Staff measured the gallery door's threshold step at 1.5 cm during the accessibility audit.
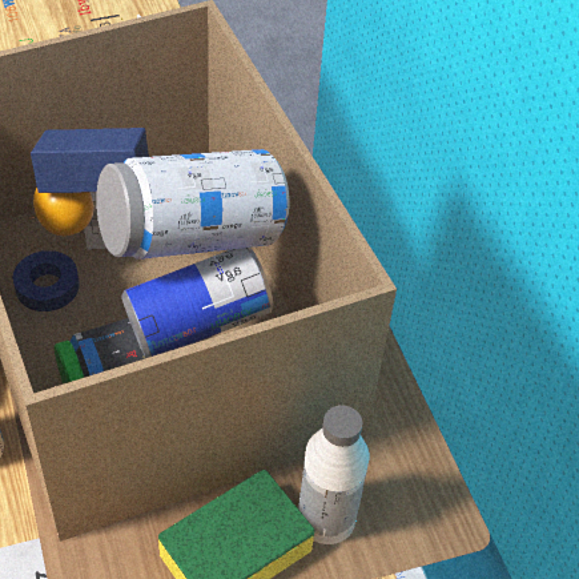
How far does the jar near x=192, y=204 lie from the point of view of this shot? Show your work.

True size ≈ 16.1 cm
Edges: (97, 211), (288, 197)
Size in the image = √((288 − 97)² + (211 − 197)²) = 192 px
Focal length ≈ 1090 px
Distance from the camera = focal length × true size ÷ size in the image = 1090 × 16.1 ÷ 192 = 91.4 cm
